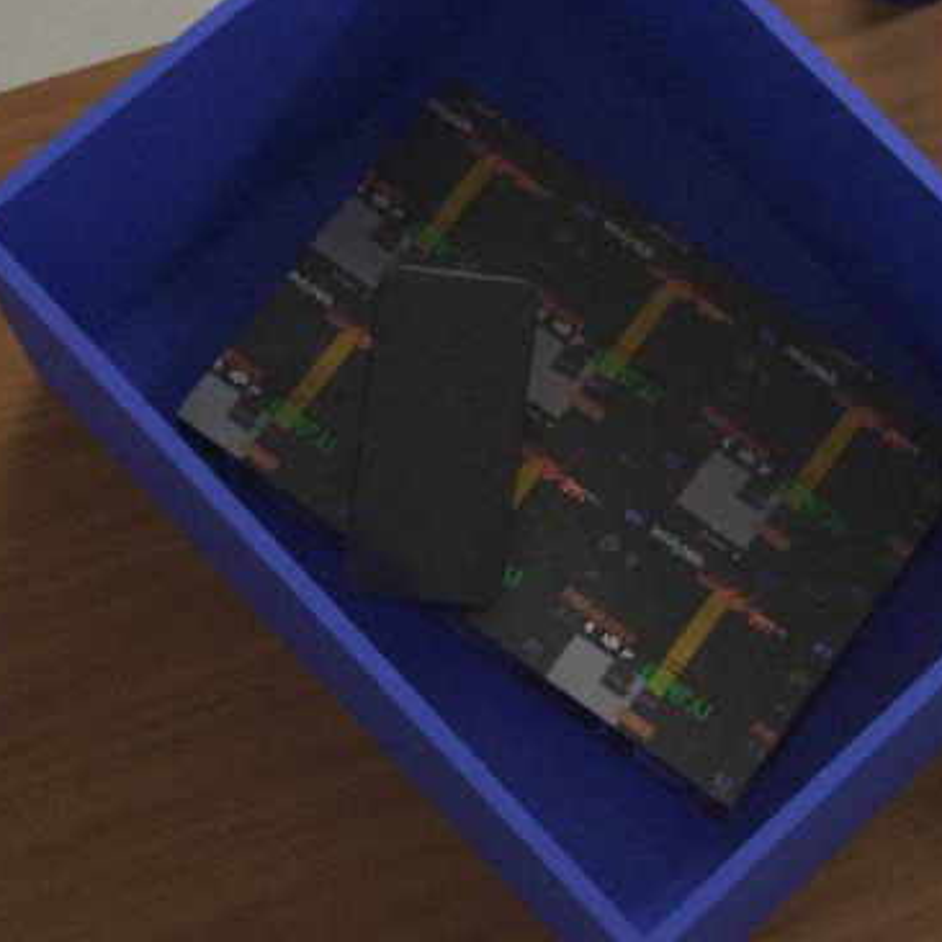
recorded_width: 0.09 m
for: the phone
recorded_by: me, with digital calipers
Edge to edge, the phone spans 0.09 m.
